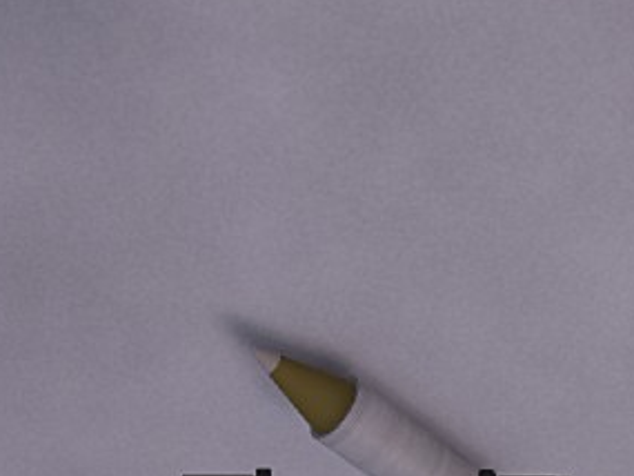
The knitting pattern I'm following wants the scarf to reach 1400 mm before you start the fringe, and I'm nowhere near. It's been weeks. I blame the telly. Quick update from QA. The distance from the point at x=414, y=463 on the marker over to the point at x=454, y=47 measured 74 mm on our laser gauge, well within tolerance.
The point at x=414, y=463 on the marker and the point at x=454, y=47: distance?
74 mm
